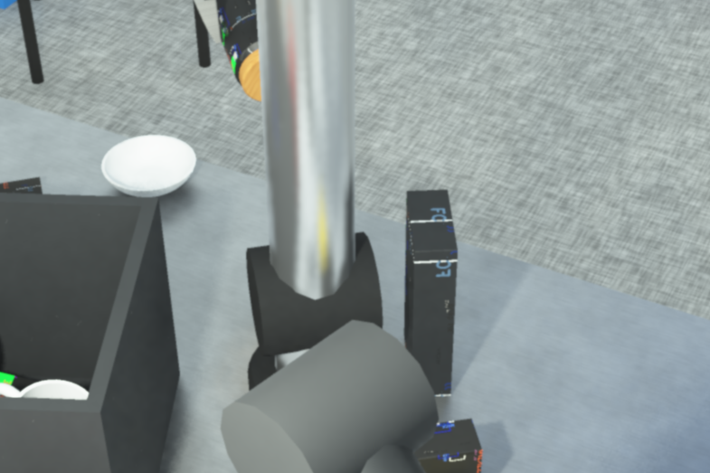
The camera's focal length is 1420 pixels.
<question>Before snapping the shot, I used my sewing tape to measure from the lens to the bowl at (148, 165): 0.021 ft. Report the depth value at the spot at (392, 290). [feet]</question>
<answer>4.9 ft from the camera.</answer>
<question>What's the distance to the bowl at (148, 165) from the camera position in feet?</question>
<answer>It looks closer to 5.4 ft, so I'd double-check that 0.021 ft.</answer>
